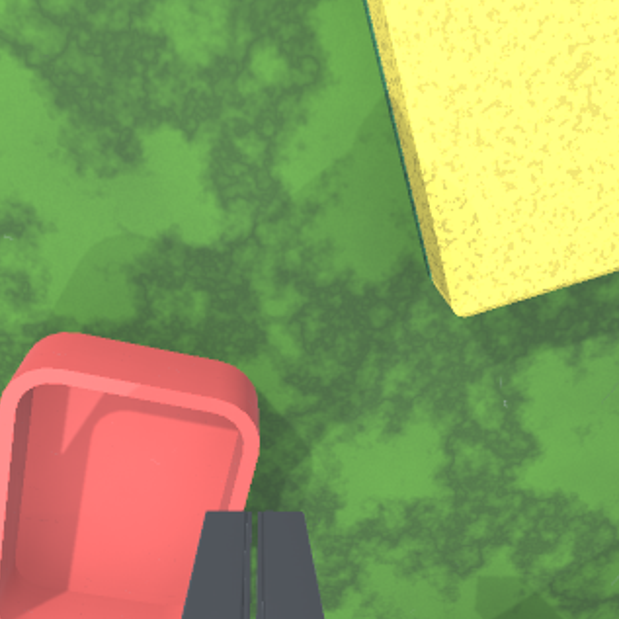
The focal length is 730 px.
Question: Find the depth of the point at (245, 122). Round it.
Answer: Approx. 19 cm.

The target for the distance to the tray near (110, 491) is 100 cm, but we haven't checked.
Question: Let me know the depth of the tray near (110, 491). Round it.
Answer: Approx. 23 cm.

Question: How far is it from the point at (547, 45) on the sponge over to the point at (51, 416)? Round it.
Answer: Approx. 16 cm.

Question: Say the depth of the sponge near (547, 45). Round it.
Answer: Approx. 17 cm.

